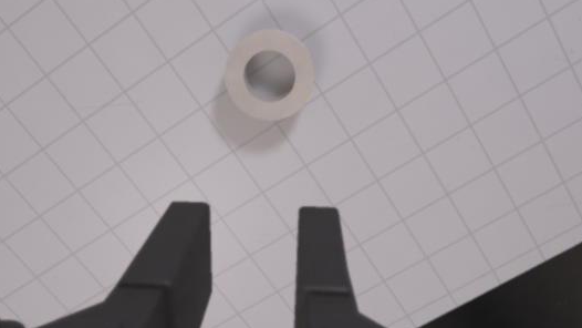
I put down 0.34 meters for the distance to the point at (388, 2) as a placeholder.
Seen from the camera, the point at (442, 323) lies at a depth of 1.48 meters.
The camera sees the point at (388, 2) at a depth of 0.29 meters.
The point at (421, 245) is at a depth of 0.34 meters.
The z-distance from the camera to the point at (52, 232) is 0.34 meters.
